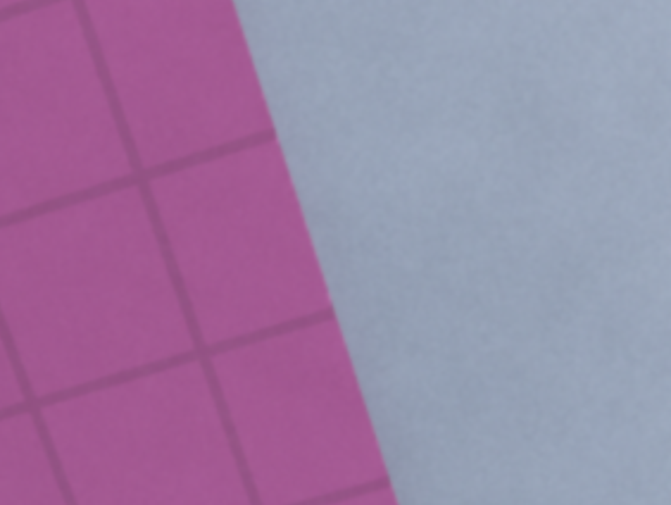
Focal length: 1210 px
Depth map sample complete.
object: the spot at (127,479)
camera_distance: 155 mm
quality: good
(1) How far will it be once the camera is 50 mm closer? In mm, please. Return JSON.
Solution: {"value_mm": 105}
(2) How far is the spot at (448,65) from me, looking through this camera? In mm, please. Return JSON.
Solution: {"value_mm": 147}
